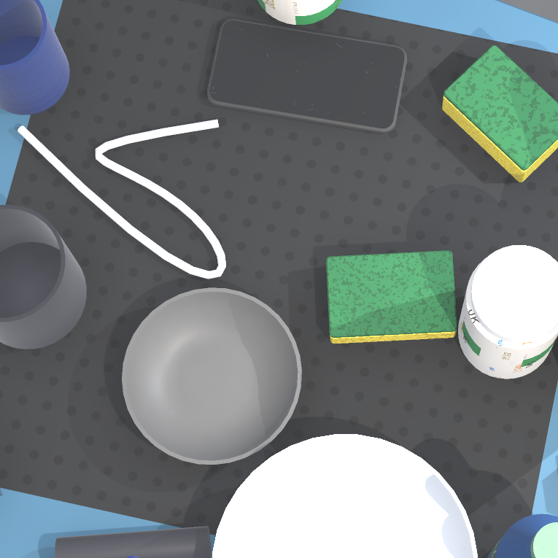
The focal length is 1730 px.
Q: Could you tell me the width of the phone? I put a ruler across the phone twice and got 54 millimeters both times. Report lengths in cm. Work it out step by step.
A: Real span = 5.4 cm (from the question)
There's nothing to calculate: the width is 5.4 cm.
